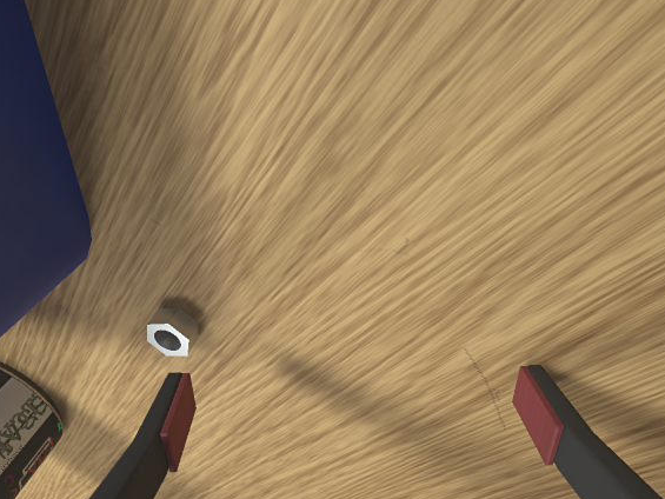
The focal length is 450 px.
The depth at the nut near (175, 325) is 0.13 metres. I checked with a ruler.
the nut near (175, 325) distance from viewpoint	0.13 metres
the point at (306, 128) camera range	0.09 metres
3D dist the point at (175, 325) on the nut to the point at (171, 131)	0.06 metres
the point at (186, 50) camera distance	0.09 metres
